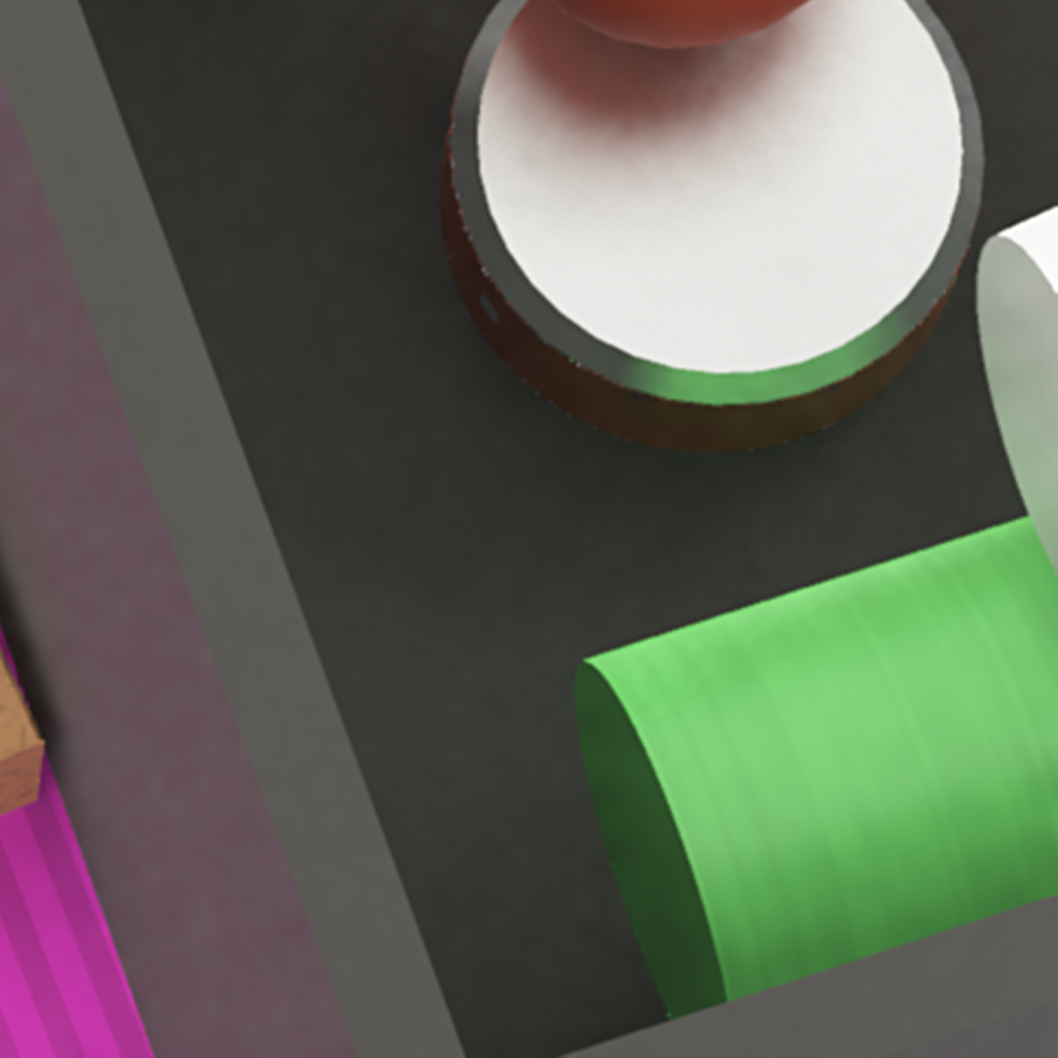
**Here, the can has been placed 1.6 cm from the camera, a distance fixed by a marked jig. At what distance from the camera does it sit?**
Roughly 1.56 metres. The 1.6 cm figure must have the wrong number or unit.

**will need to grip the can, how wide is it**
0.09 metres

